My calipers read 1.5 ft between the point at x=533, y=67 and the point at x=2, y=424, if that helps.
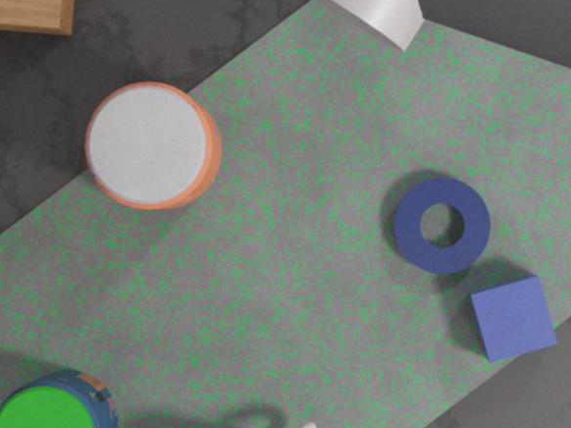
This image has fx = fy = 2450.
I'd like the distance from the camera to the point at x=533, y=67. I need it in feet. 5.8 ft
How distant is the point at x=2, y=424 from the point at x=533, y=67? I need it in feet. 1.5 ft
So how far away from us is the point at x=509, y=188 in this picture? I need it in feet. 5.8 ft
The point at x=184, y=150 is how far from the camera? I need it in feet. 5.3 ft
